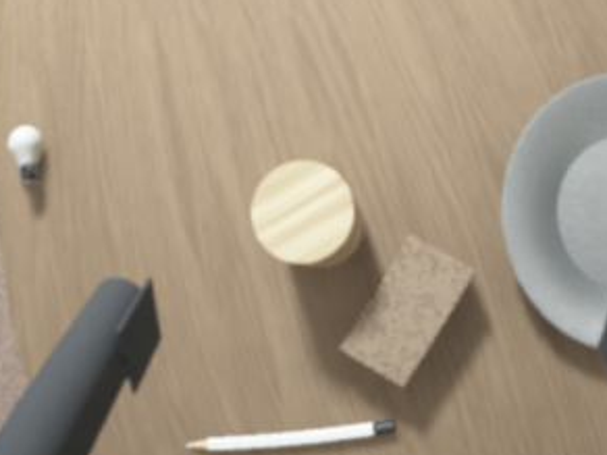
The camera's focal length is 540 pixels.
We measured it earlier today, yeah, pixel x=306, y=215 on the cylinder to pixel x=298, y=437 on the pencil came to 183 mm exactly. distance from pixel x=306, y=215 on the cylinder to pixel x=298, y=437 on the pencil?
183 mm
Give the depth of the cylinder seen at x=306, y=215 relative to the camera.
about 353 mm
